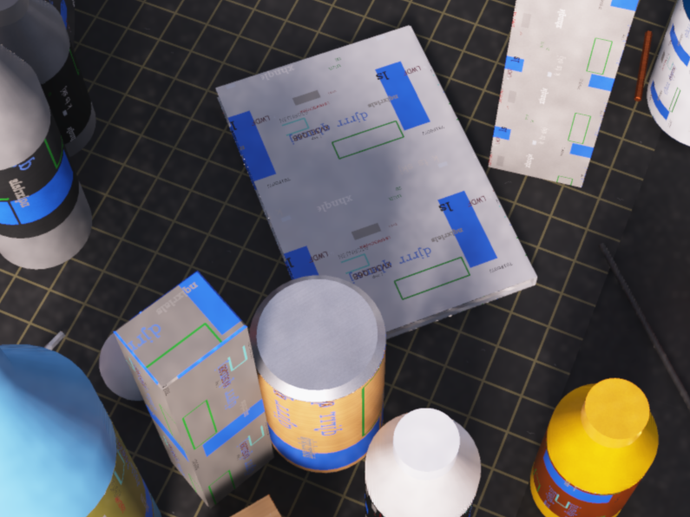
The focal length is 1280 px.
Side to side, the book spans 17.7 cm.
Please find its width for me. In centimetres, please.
17.7 cm.
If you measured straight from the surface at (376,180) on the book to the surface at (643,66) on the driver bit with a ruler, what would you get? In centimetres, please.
25.7 cm.
